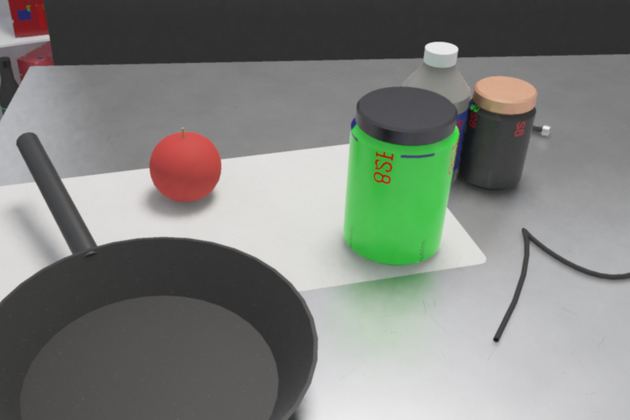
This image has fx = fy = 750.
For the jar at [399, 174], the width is 8.4 centimeters.
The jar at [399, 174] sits 60 centimeters from the camera.
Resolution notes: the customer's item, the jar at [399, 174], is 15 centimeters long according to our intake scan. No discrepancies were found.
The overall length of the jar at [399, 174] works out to 15 centimeters.
